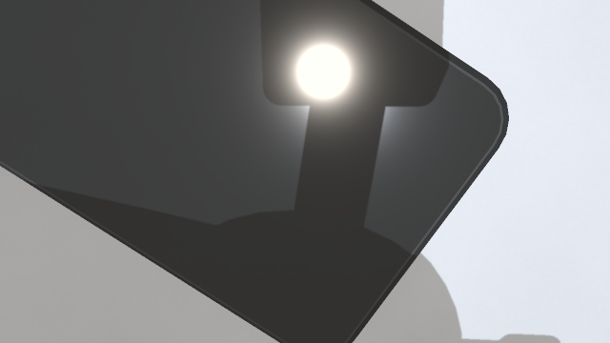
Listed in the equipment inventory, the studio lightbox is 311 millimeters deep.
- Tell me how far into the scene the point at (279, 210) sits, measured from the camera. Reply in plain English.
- 102 millimeters, roughly.
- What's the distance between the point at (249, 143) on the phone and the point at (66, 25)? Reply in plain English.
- Around 44 millimeters.
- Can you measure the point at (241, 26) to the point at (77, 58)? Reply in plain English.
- 34 millimeters
